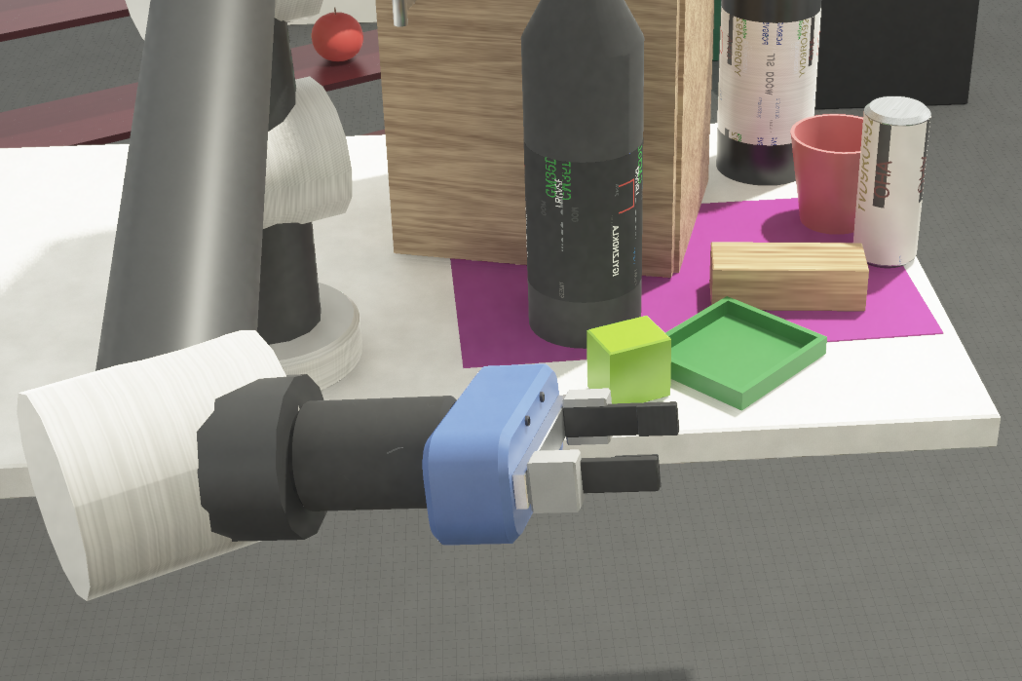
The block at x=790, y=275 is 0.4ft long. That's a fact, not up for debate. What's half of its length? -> 0.2ft
